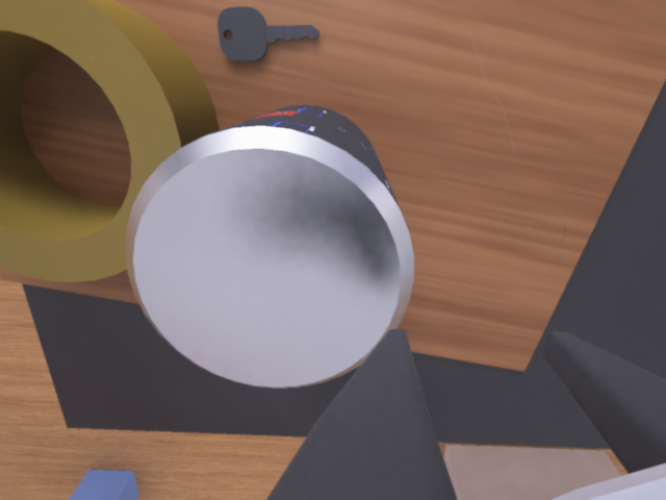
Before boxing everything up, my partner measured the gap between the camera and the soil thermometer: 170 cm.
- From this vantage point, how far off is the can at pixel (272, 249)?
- The depth is 9.4 cm.
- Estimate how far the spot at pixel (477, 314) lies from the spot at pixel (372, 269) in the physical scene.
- Somewhere around 15.4 cm.
